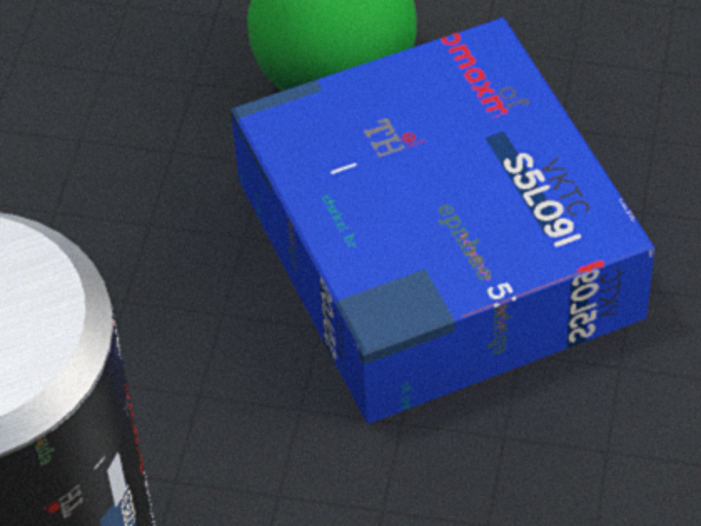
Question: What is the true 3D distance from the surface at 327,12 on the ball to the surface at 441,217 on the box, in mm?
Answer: I'd say 64 millimeters.

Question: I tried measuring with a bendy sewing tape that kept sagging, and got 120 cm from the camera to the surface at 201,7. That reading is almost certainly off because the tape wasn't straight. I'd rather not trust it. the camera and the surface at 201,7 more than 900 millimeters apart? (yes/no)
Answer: No

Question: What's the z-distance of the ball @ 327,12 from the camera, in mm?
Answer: Roughly 558 millimeters.

